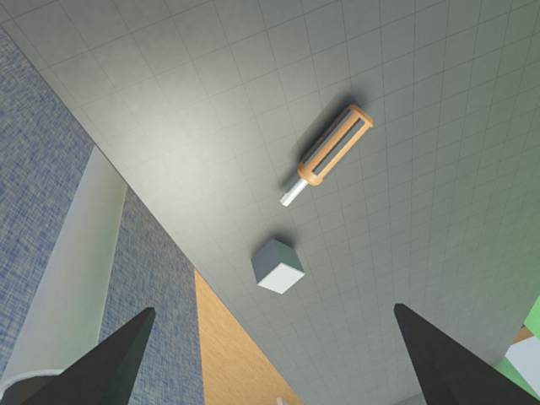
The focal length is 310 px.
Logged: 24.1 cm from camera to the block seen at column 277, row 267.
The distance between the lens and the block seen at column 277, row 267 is 24.1 cm.
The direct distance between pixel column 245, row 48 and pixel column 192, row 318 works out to 95.8 cm.
